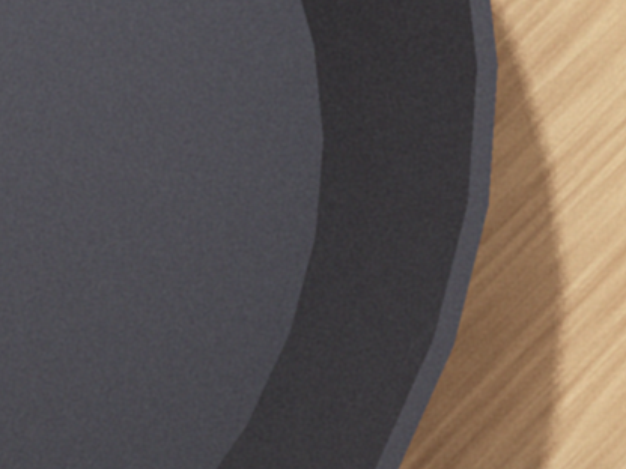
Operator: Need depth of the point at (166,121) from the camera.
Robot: Around 35.5 cm
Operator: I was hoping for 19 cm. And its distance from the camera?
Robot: Around 35.5 cm
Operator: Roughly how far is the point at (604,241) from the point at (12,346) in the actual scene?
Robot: Around 9.7 cm
